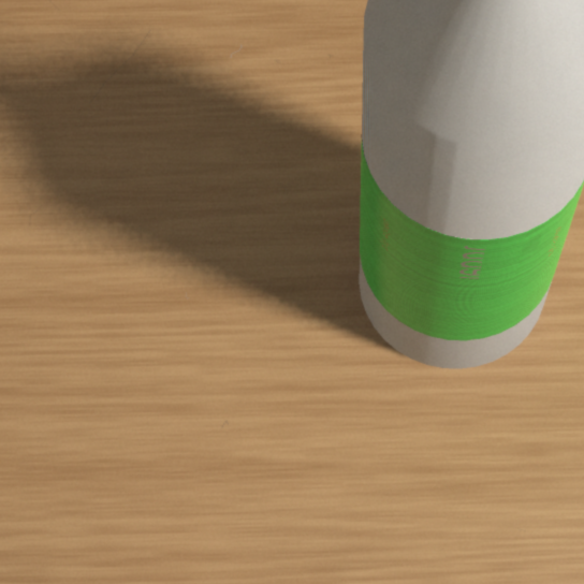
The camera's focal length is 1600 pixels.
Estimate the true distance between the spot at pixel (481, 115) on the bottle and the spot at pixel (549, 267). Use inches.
About 6.4 inches.
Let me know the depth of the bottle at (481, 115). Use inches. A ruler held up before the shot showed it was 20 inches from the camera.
20 inches.
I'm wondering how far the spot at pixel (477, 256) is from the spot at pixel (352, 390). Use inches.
About 5.8 inches.
